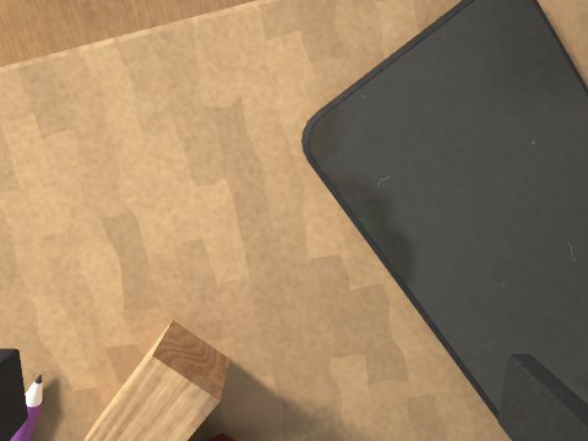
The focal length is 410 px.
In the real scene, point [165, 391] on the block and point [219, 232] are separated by 5.1 cm, point to point.
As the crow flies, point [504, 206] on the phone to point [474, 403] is 7.3 cm.
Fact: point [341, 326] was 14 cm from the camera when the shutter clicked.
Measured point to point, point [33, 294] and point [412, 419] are 13.9 cm apart.
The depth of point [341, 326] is 14 cm.
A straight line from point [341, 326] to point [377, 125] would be 6.7 cm long.
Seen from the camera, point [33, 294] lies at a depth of 13.5 cm.
